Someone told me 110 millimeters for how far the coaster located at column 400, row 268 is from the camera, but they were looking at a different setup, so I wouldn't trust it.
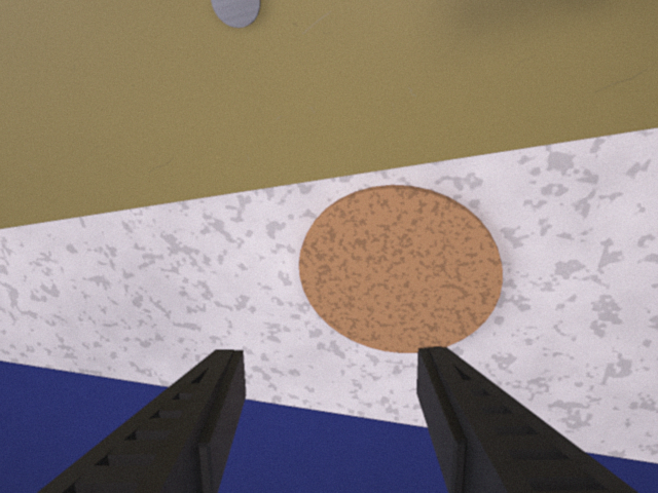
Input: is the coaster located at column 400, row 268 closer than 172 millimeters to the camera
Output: no
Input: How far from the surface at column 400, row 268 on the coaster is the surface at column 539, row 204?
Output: 66 millimeters
